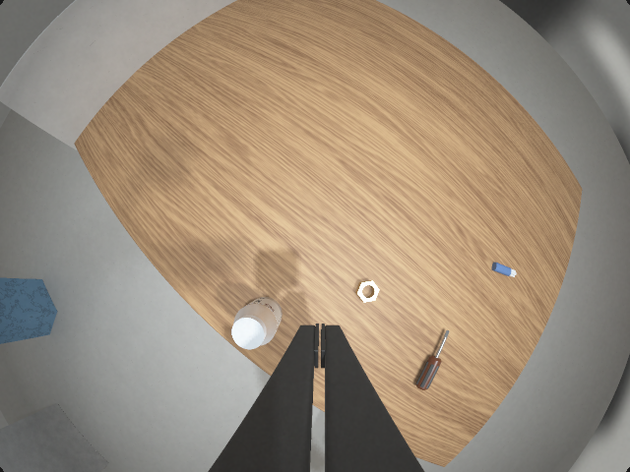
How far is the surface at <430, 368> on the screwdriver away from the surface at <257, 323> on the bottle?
about 25.1 cm
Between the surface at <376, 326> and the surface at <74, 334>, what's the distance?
about 161.7 cm
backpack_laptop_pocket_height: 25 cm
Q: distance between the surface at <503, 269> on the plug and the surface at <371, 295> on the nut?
about 23.6 cm
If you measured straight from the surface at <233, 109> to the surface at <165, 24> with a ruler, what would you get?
about 32.4 cm
